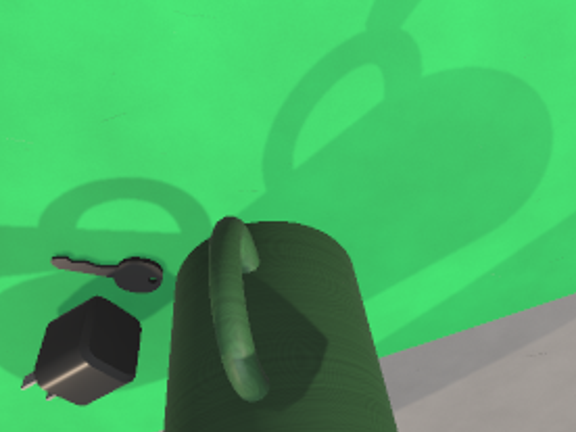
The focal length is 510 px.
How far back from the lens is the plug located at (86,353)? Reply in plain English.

That's 8.5 inches.

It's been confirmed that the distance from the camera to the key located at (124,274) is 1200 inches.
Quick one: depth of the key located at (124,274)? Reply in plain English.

I think there's been a mix-up: it looks like 9.2 inches, not 1200 inches.

